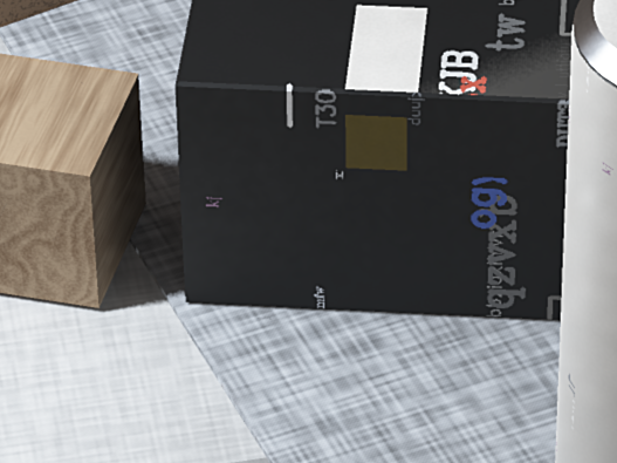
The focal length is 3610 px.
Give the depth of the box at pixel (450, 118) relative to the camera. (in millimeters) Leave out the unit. 825
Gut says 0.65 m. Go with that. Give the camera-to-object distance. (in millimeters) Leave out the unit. 825
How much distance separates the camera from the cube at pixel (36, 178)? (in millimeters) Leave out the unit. 846
